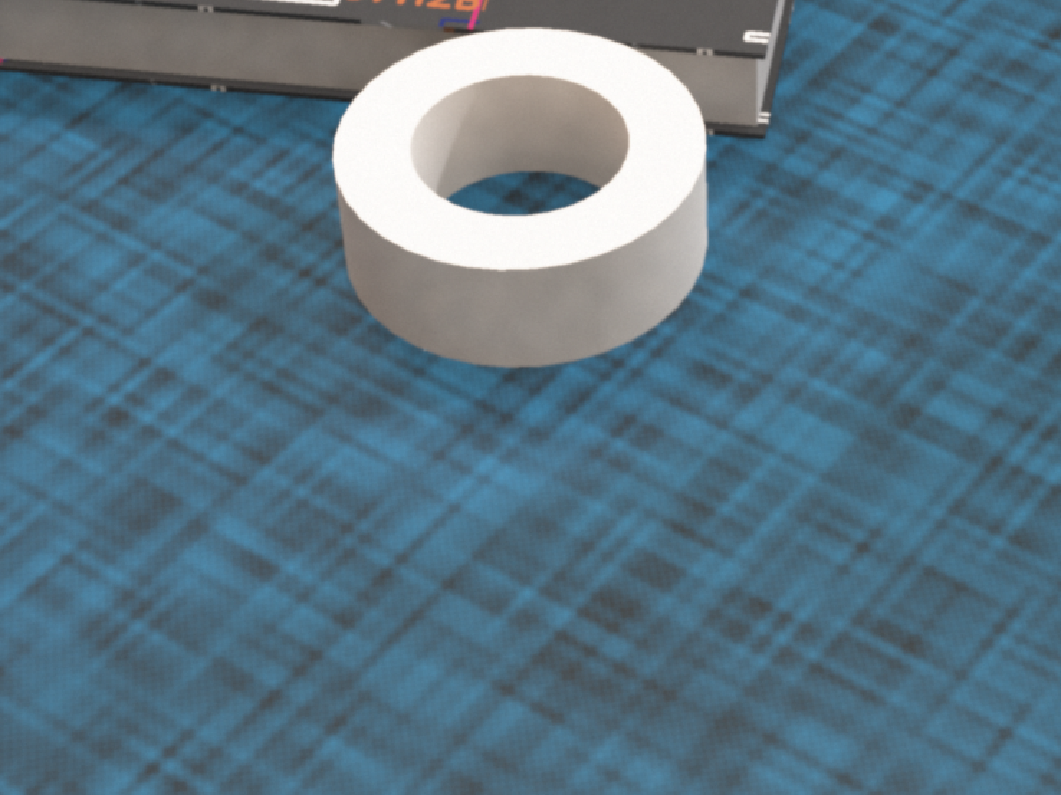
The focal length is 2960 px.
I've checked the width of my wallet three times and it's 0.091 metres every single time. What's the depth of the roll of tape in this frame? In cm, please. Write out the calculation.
True span ≈ 5.2 cm
Opposite edges: (340, 205), (705, 190)
Span in the image = √((705 − 340)² + (205 − 190)²) = 365 px
Distance from the camera = focal length × true span ÷ span in the image = 2960 × 5.2 ÷ 365 = 42.2 cm
